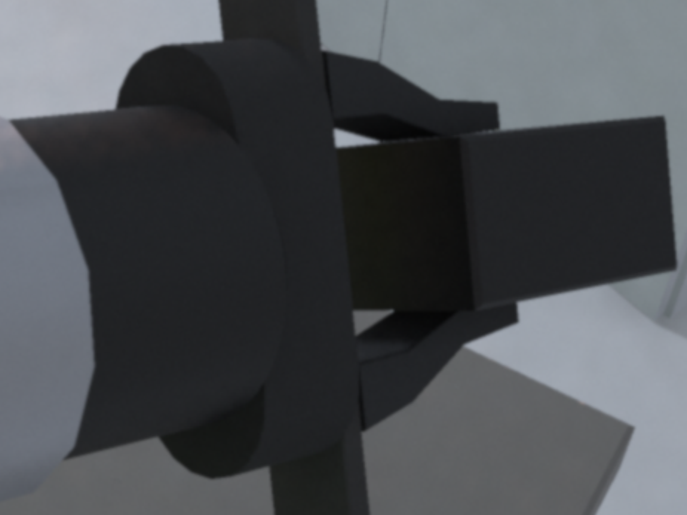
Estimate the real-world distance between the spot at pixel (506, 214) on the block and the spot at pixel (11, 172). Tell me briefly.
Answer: ~12.7 centimeters
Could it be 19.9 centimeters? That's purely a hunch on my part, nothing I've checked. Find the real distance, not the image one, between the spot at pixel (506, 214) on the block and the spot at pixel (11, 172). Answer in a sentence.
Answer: That's roughly 12.7 centimeters.
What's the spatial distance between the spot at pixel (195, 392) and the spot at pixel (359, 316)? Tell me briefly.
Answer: Around 27.9 centimeters, point to point.
